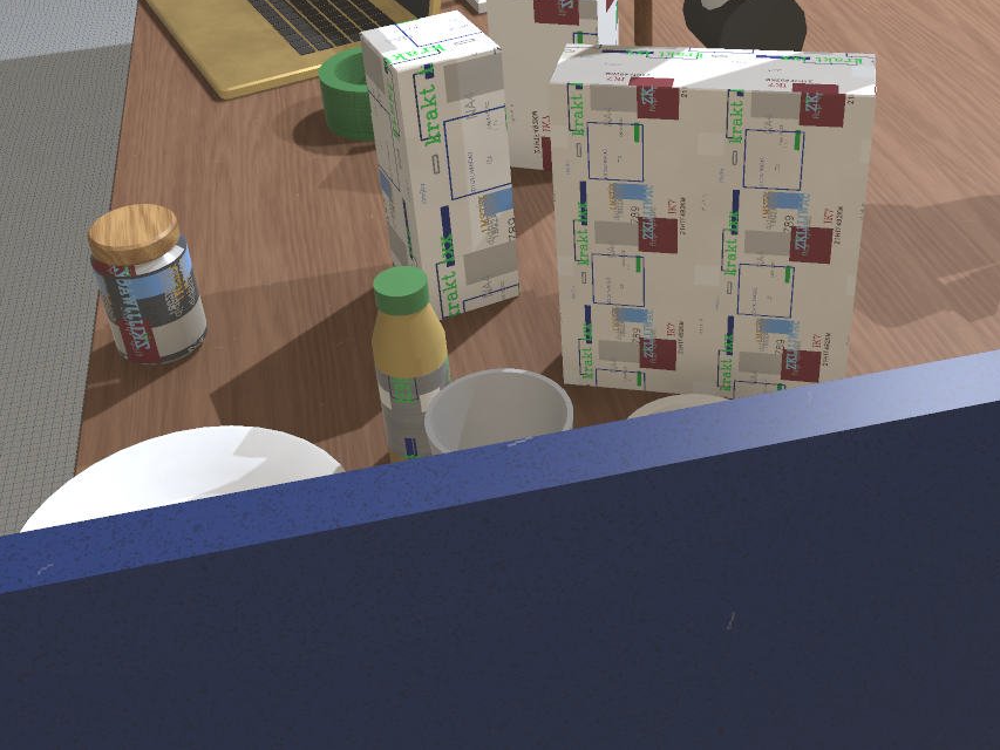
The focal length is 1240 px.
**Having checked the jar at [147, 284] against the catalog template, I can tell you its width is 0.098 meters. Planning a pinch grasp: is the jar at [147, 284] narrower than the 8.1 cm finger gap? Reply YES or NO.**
NO

